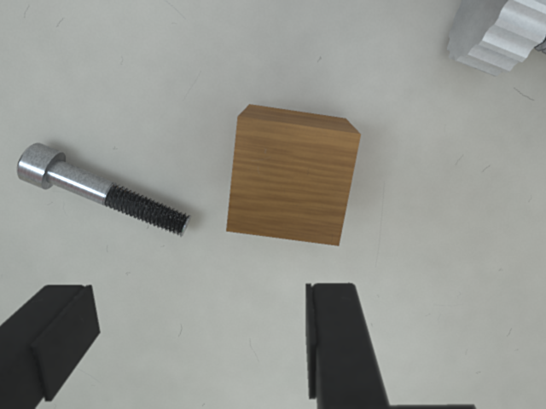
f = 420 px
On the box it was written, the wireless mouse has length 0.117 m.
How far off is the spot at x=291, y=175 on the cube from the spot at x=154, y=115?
My estimate is 0.078 m.

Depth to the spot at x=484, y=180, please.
The depth is 0.198 m.

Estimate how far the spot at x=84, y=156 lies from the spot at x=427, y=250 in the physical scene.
It comes to 0.175 m.

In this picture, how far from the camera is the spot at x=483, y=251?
0.21 m, roughly.

